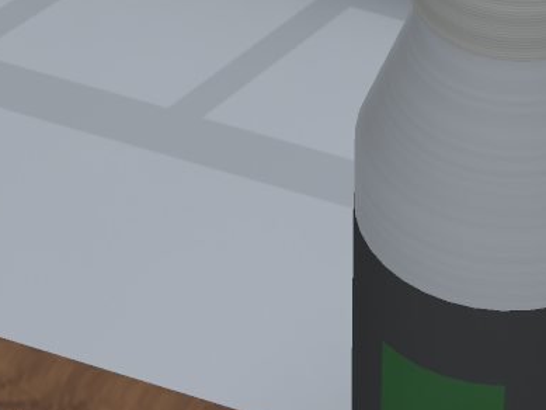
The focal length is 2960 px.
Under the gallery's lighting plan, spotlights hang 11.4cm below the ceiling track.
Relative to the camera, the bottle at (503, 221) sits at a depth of 41.3cm.
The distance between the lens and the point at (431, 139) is 41.2cm.
